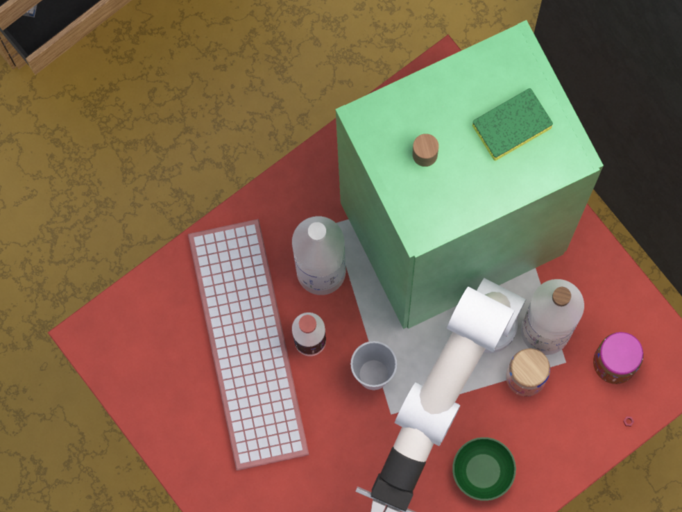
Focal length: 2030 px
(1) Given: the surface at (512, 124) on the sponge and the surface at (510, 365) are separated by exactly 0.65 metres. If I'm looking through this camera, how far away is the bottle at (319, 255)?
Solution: 3.72 metres.
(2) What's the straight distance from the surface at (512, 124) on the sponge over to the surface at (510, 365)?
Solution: 0.65 metres.
